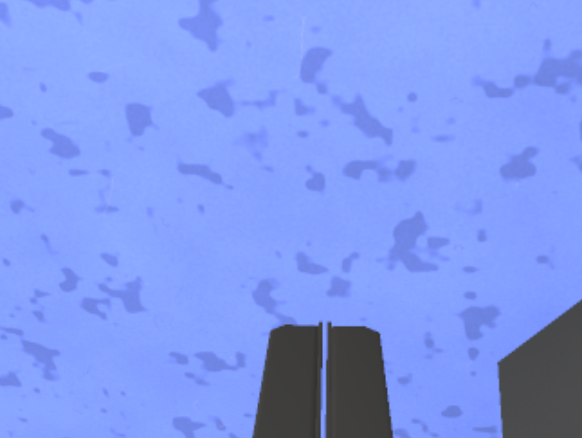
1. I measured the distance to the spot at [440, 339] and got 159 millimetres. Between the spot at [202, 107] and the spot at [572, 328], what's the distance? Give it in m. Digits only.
0.075
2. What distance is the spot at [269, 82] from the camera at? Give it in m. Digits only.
0.129
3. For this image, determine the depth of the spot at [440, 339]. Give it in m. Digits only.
0.159
